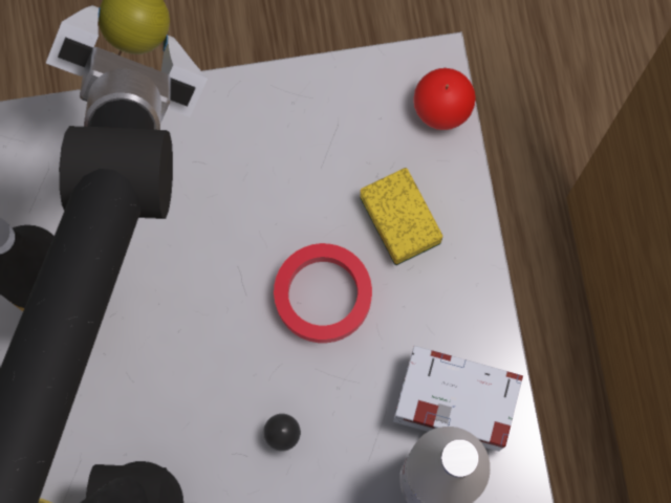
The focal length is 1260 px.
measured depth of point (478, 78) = 238.8 centimetres
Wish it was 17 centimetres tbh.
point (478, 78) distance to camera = 238.8 centimetres
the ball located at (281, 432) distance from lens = 131.7 centimetres
